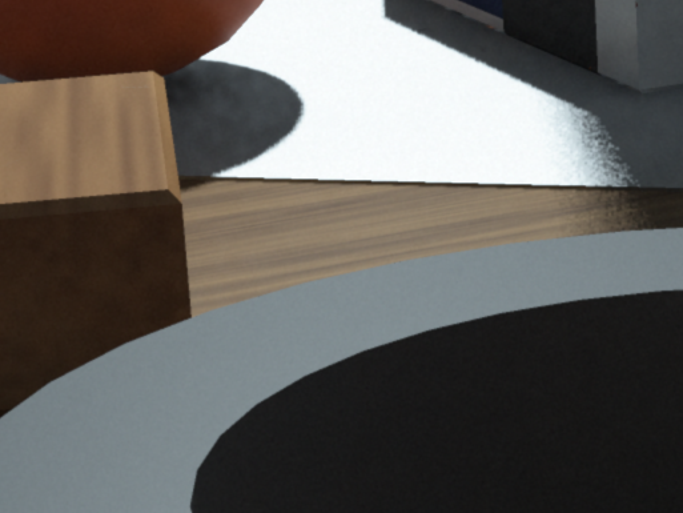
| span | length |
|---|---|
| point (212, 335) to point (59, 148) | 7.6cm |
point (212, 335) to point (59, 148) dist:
7.6cm.
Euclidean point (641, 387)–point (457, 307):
1.6cm.
